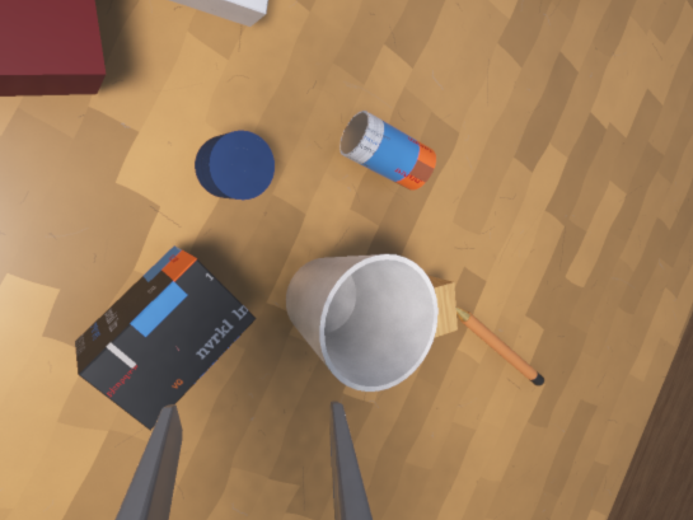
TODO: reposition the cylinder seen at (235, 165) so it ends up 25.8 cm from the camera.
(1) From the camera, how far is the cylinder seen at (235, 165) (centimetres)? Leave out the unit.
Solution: 29
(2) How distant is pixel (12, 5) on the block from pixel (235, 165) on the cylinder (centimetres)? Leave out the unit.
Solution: 12.7
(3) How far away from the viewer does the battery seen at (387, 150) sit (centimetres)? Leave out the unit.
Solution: 34.4
